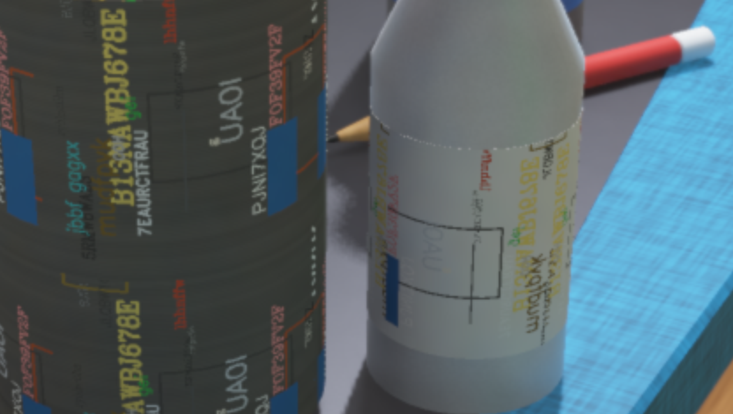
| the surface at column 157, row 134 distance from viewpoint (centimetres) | 39 |
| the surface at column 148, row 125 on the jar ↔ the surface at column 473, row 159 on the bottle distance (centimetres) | 8 |
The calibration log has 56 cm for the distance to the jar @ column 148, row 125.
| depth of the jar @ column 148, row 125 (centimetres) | 56 |
